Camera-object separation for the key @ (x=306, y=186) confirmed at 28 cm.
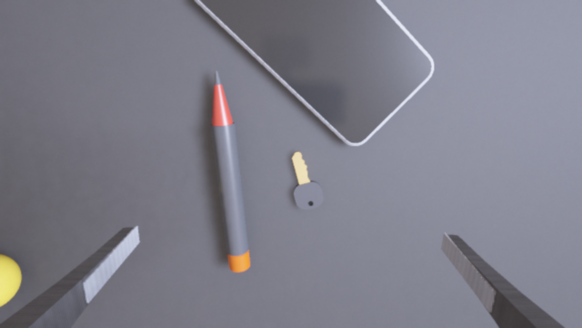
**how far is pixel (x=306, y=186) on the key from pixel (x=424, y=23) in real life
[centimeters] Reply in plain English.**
Straight line: 15 cm.

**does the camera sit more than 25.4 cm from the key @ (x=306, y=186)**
Yes

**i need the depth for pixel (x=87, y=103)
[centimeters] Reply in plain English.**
Depth: 26.2 cm.

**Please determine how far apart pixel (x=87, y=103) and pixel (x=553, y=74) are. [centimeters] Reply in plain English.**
It comes to 35.5 cm.

